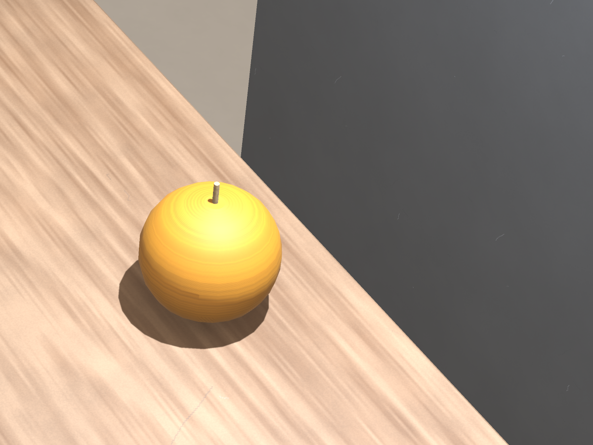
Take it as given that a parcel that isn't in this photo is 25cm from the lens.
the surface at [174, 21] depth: 237.1cm
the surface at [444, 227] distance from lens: 104cm
